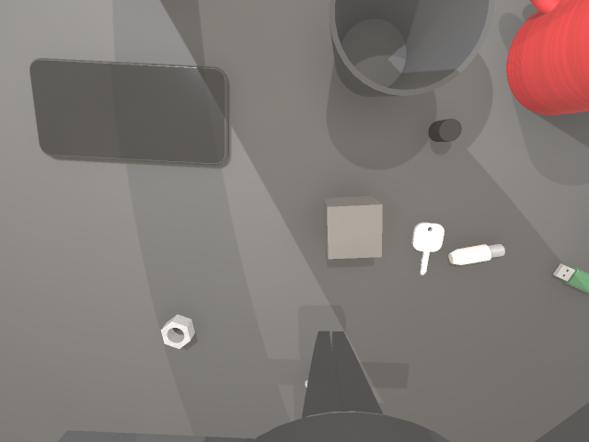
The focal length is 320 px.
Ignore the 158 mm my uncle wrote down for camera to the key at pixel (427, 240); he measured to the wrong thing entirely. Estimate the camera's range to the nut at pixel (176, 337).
313 mm.
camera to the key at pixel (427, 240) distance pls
287 mm.
